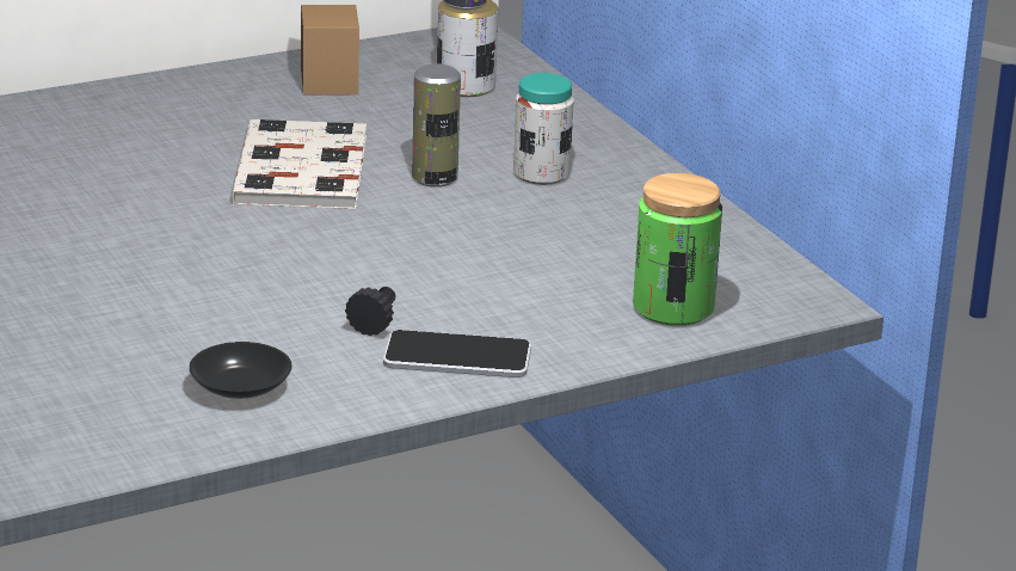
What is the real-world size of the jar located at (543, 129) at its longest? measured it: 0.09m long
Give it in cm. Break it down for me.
Real size ≈ 9.0 cm (from the question)
Answer: 9.0 cm
